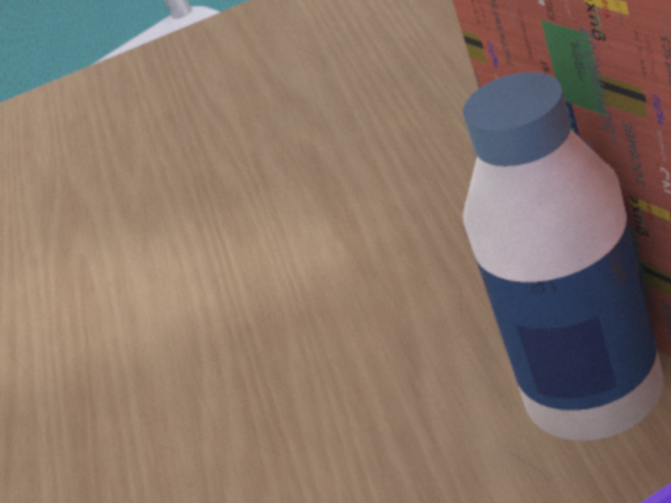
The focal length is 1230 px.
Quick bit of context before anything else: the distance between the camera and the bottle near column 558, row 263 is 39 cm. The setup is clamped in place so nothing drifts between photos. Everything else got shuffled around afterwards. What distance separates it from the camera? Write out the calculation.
Distance ~ 39.0 cm (your figure)
Answer: 39.0 cm
